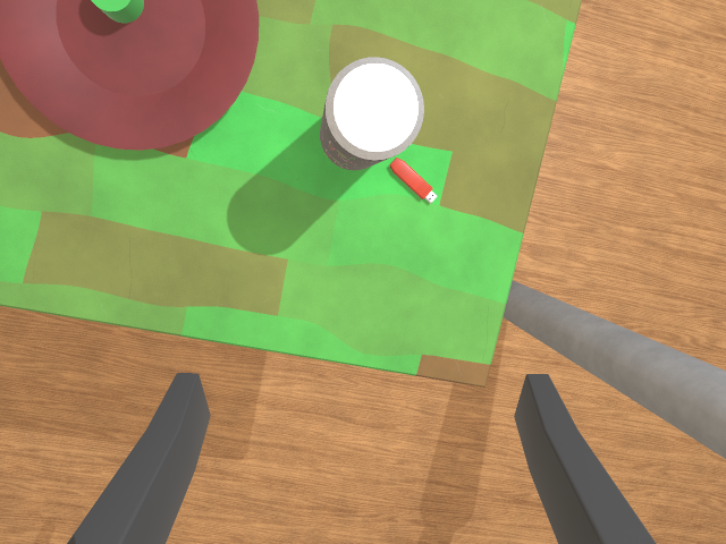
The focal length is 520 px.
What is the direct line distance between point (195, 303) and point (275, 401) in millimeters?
about 957 mm
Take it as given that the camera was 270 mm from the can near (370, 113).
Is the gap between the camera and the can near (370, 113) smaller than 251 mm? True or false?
false
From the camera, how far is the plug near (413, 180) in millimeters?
about 405 mm
